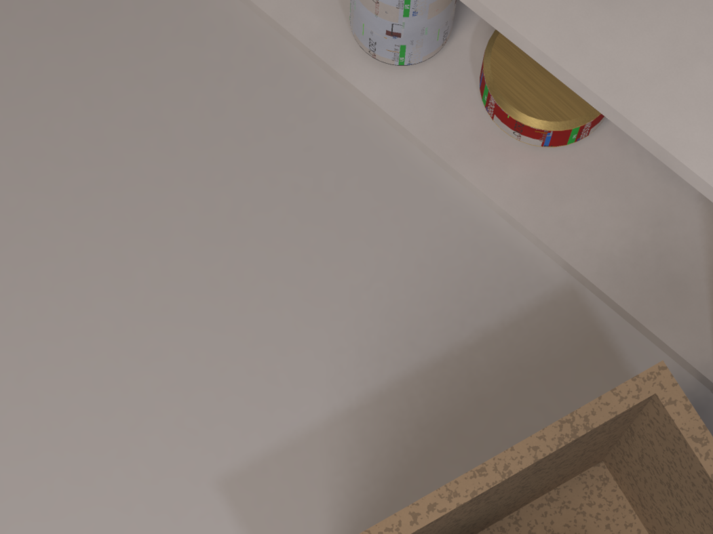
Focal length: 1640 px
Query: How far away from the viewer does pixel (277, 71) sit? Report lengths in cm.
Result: 105.7 cm
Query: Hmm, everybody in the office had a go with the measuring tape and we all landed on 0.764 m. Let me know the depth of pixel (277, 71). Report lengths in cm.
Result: 76.4 cm
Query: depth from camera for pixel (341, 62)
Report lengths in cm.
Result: 75.5 cm
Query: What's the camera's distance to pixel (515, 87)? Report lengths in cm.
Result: 72.5 cm
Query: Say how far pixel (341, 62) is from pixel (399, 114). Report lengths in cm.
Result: 3.7 cm
